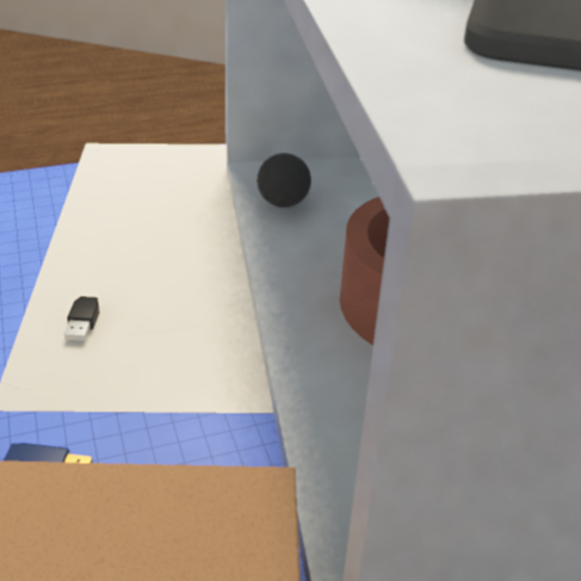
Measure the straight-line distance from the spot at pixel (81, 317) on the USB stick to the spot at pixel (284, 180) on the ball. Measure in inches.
Roughly 6.3 inches.
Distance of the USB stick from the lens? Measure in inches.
Roughly 18.1 inches.
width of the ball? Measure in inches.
Roughly 1.4 inches.
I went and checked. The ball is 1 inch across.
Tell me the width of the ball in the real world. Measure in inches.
1 inch.
